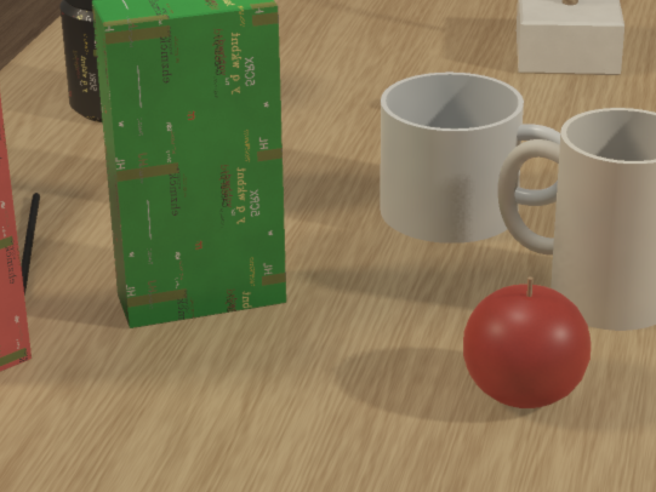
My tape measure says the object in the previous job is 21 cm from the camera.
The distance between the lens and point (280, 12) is 132.8 cm.
